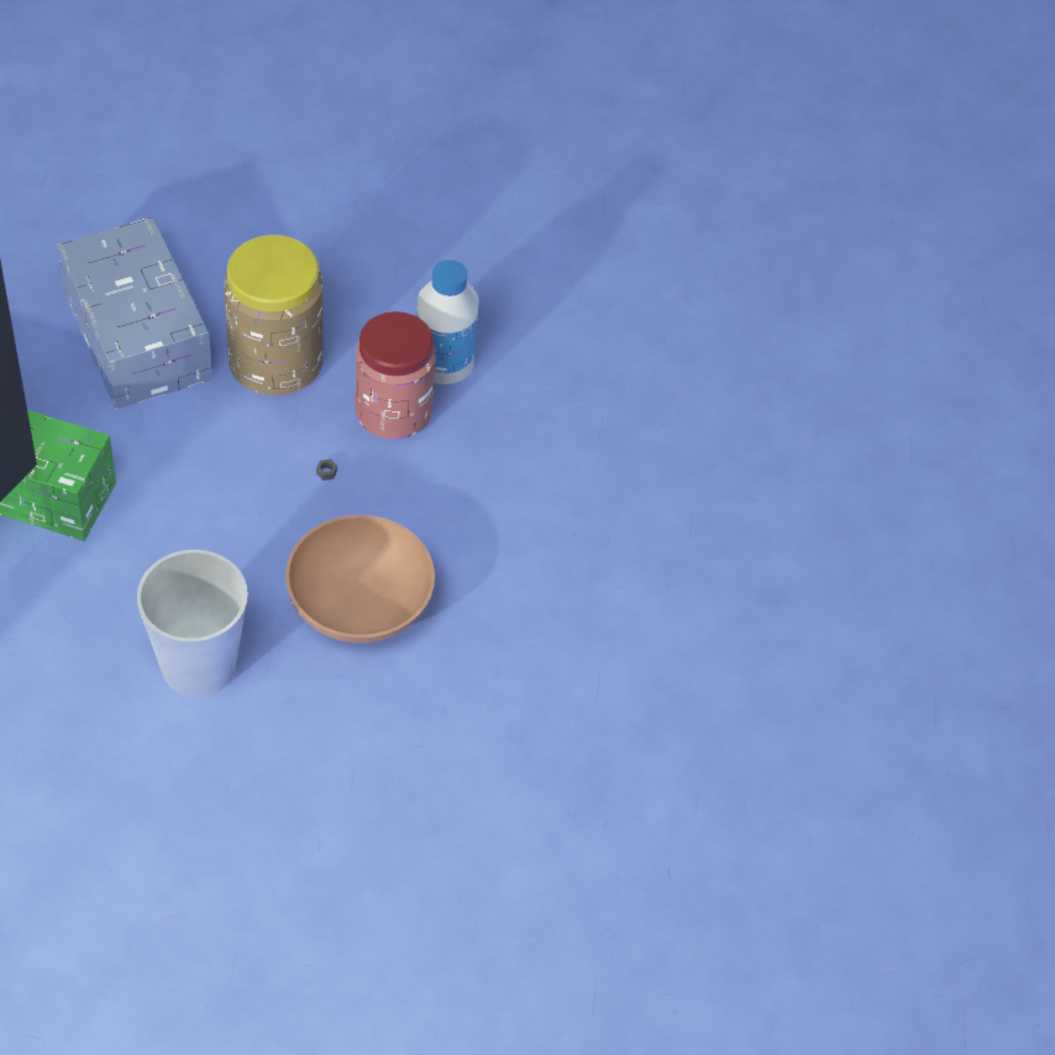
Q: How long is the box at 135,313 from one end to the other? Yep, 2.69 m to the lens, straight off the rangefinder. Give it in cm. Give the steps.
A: Depth ≈ 269.0 cm (given)
Endpoints: (100, 231), (170, 391)
Span in pixels = √((170 - 100)² + (391 - 231)²) = 175 px
Focal length ≈ 2200 px
Actual span = depth × span in pixels / focal length = 269.0 × 175 / 2200 = 21.4 cm
